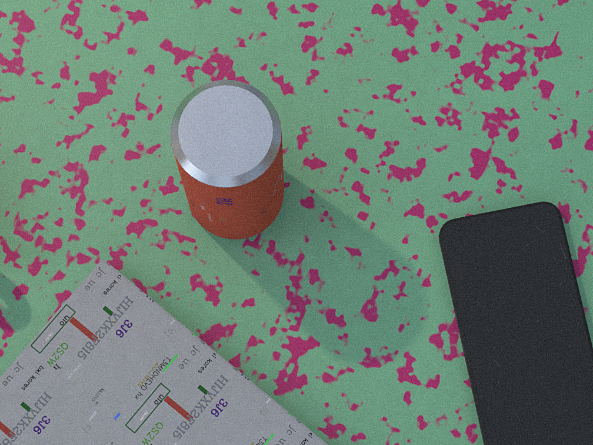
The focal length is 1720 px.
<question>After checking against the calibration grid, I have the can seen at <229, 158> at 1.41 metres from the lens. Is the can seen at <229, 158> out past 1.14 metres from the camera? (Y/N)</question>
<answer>Y.</answer>
